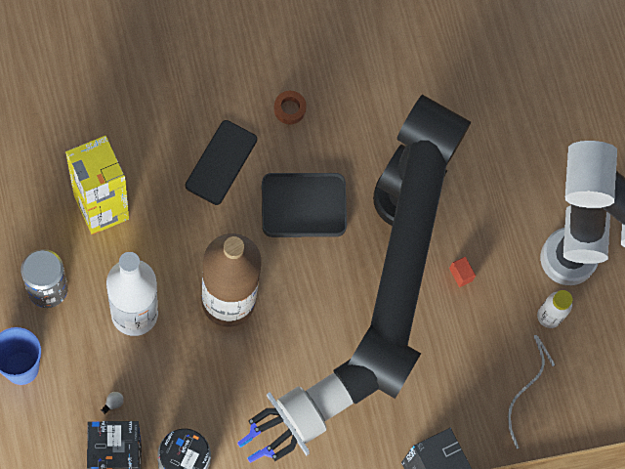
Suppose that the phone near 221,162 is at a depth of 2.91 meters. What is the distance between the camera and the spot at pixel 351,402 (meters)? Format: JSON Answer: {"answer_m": 2.58}
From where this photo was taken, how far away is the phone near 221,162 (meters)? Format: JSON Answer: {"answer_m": 2.91}
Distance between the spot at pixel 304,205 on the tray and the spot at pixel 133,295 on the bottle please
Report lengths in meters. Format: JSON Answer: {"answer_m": 0.41}
